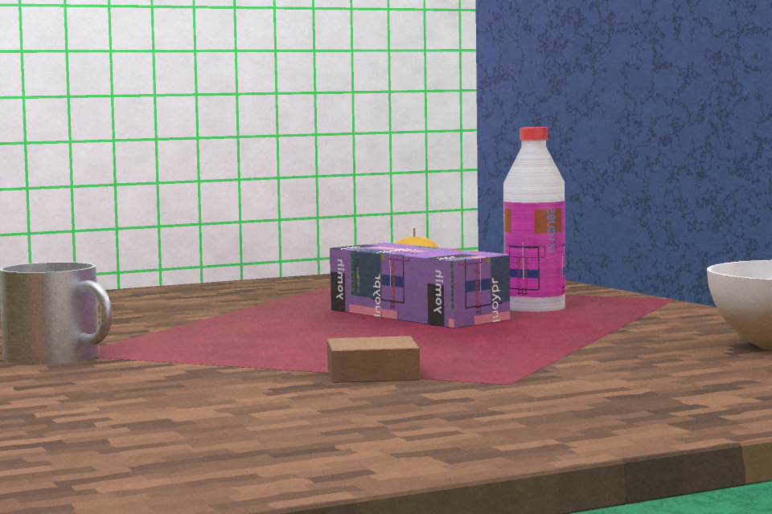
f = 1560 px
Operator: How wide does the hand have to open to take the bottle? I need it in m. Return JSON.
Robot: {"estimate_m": 0.06}
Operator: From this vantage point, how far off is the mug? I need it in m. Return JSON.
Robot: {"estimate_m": 1.39}
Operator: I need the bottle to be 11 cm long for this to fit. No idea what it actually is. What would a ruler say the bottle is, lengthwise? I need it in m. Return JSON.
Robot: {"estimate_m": 0.2}
